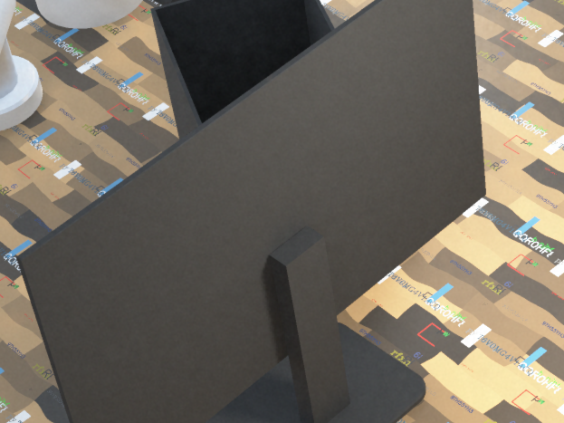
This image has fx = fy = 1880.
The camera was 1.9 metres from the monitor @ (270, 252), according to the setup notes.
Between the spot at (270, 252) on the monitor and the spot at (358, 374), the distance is 0.28 metres.
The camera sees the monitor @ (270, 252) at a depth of 1.9 metres.
